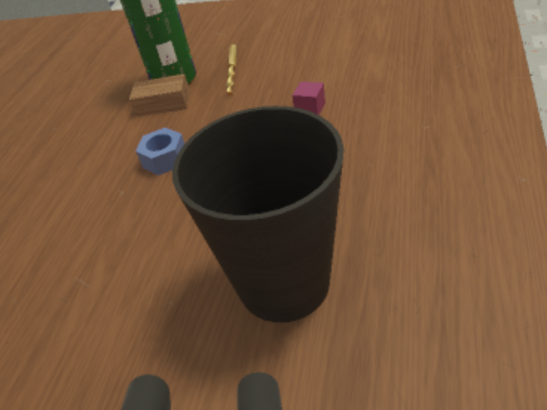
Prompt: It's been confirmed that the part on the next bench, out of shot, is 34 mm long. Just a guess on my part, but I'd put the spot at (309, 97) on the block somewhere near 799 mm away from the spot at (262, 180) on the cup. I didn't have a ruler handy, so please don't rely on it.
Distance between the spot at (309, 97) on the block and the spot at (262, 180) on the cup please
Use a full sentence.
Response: A string stretched from the spot at (309, 97) on the block to the spot at (262, 180) on the cup would measure 161 mm.

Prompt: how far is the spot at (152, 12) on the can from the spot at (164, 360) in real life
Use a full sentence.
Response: As the crow flies, the spot at (152, 12) on the can to the spot at (164, 360) is 335 mm.

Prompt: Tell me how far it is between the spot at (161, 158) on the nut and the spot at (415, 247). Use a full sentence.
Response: The distance from the spot at (161, 158) on the nut to the spot at (415, 247) is 226 mm.

